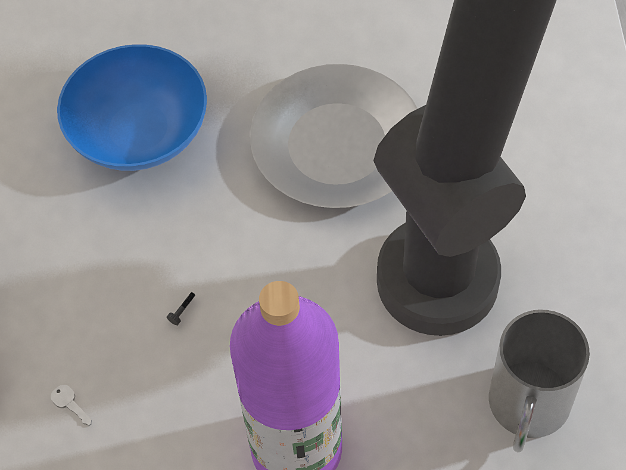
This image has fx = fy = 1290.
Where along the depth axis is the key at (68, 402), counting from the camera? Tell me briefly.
1.264 meters.
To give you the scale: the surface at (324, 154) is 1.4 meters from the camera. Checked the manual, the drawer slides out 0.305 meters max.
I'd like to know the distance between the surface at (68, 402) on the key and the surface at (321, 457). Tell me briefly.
0.271 meters
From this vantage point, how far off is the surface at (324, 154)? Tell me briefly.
That's given as 1.4 meters.
